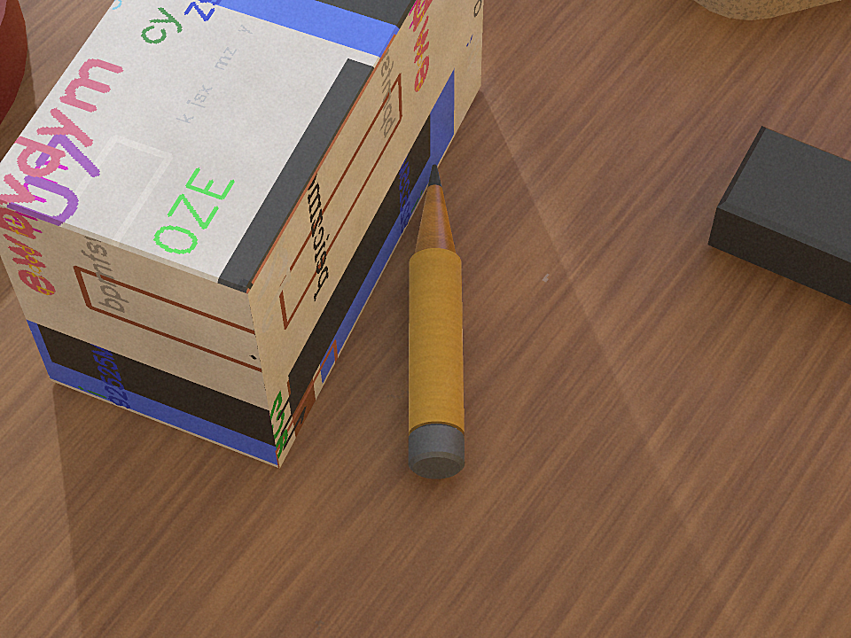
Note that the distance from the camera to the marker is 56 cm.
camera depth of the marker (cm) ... 56
